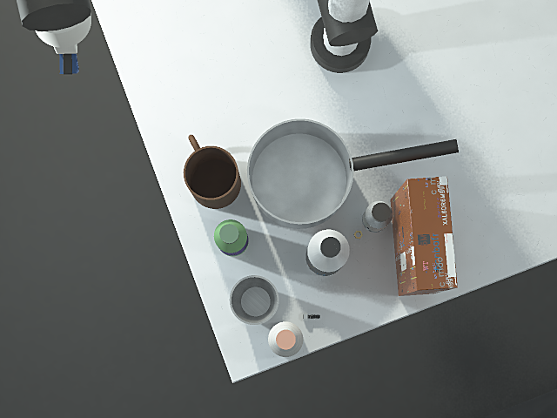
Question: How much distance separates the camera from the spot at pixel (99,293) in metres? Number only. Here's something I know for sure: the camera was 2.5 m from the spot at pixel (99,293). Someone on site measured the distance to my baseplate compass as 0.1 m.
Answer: 2.5

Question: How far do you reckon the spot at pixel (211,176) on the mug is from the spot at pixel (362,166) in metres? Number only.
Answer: 0.26

